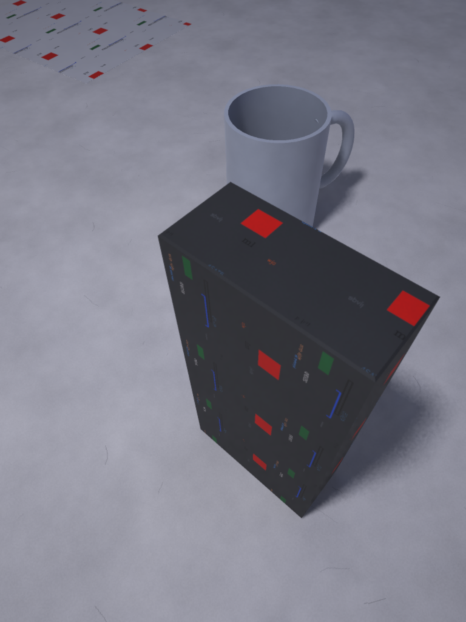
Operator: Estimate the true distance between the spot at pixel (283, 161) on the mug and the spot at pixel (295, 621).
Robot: 0.275m
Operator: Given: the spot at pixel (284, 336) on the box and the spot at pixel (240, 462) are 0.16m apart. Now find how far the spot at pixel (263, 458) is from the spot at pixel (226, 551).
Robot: 0.063m
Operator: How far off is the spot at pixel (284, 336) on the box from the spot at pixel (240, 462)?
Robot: 0.16m
